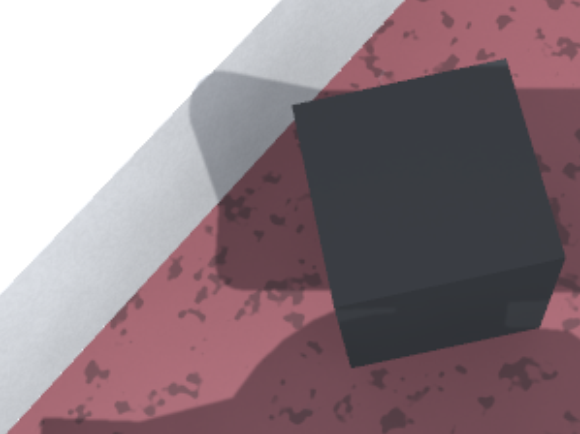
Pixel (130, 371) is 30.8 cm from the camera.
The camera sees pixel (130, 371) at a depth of 30.8 cm.
